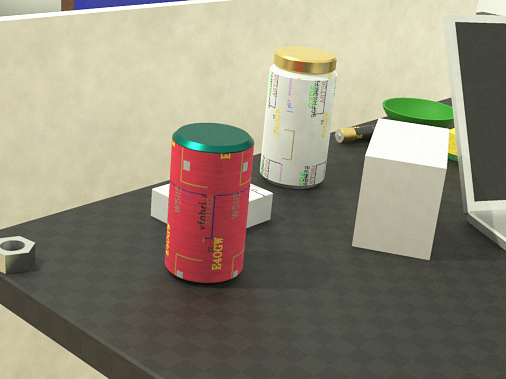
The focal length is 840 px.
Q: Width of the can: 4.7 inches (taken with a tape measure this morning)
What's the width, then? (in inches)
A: 4.7 inches
